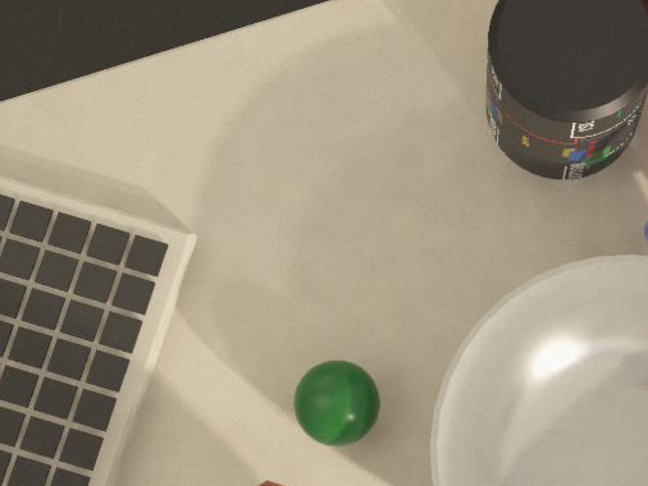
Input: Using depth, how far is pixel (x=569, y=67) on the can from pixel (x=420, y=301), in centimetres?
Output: 15 cm.
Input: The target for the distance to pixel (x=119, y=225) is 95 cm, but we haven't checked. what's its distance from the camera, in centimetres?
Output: 98 cm.
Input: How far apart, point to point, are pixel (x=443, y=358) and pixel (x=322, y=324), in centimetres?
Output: 6 cm.
